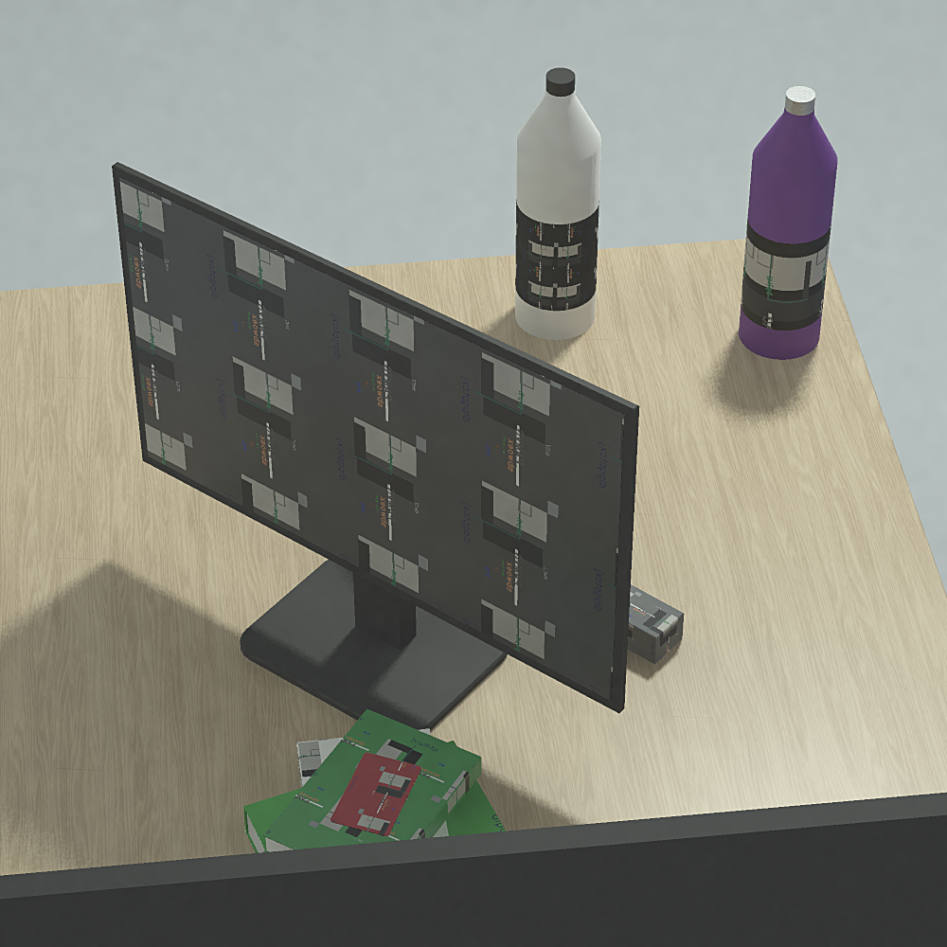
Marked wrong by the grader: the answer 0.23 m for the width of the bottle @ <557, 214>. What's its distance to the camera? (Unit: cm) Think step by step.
Real size ≈ 8.7 cm
Edge pixels: (517, 202), (599, 204)
Size in the image = √((599 − 517)² + (204 − 202)²) = 82 px
Focal length ≈ 2790 px
Distance = focal length × real size ÷ size in the image = 2790 × 8.7 ÷ 82 = 296.0 cm
